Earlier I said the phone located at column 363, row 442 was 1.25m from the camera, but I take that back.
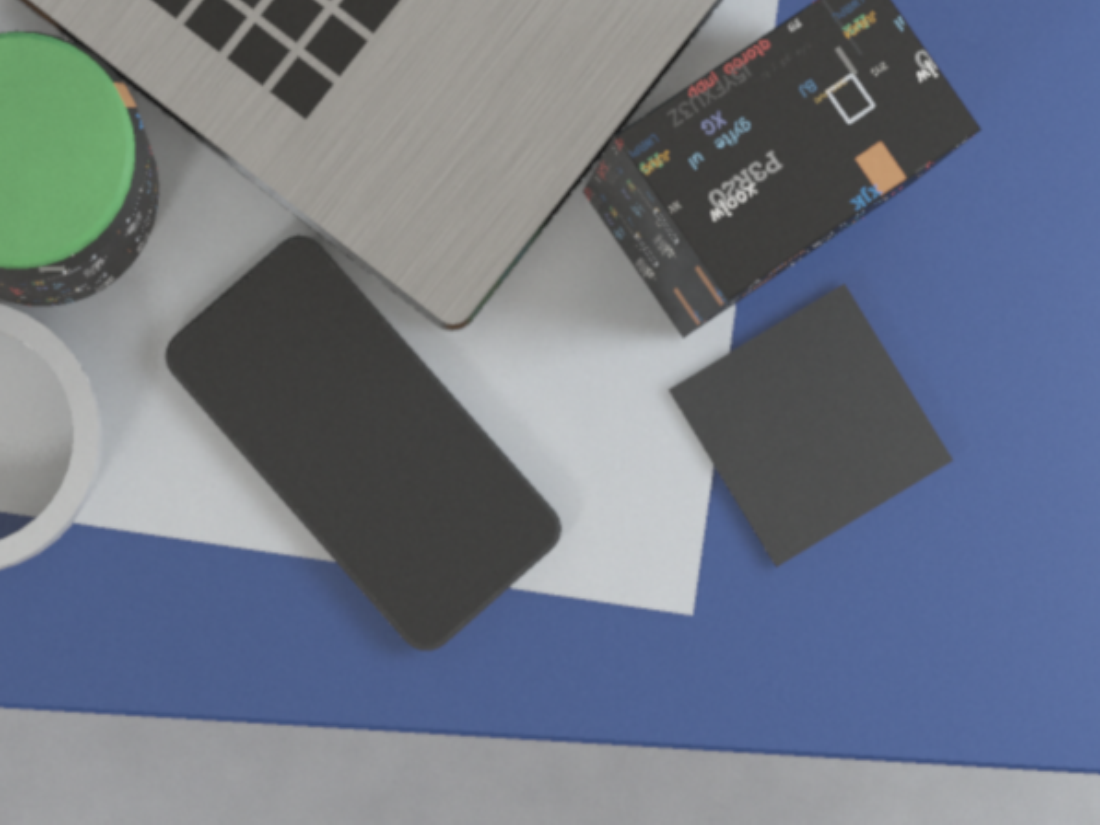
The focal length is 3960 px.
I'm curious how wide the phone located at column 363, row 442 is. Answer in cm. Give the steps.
Depth ≈ 135.8 cm
Edge pixels: (290, 507), (437, 378)
Size in pixels = sqrt((437 - 290)^2 + (507 - 378)^2) = 196 px
True size = depth * size in pixels / focal length = 135.8 * 196 / 3960 = 6.7 cm
